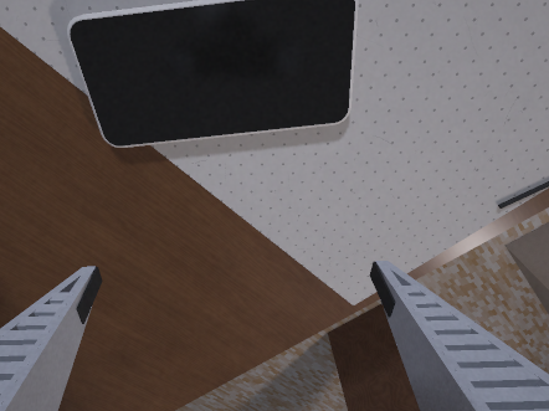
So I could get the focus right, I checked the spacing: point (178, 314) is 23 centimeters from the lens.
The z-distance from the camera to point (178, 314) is 23 centimeters.
